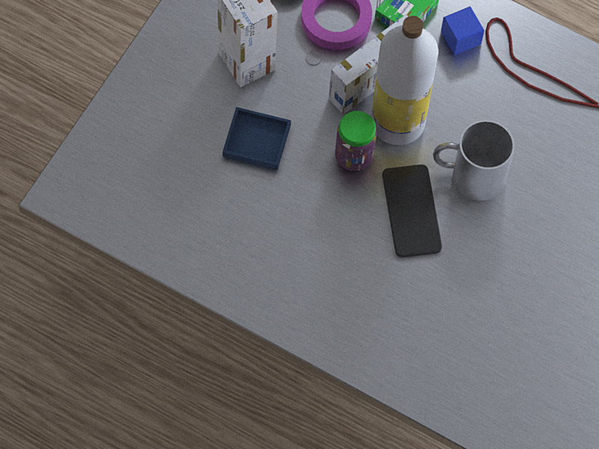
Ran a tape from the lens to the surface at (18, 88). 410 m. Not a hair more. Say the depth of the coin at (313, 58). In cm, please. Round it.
It's about 347 centimetres away.
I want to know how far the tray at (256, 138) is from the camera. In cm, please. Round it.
340 centimetres from the camera.
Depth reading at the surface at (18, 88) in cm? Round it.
I think there's been a mix-up: it looks like 412 centimetres, not 410 m.
